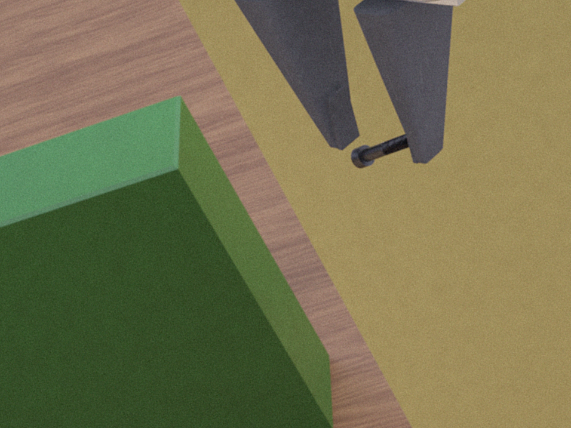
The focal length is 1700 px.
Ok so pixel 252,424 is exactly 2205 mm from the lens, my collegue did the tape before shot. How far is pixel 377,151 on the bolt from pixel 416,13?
71 mm
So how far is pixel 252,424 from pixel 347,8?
1495 mm
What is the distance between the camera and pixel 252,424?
2205 mm
